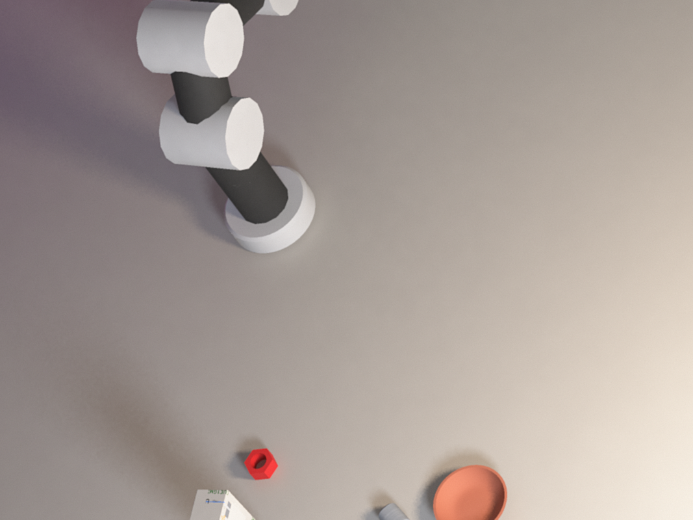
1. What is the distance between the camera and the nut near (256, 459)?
2.8 meters
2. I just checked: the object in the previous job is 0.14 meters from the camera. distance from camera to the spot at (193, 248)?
3.02 meters
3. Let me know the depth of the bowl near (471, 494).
2.67 meters
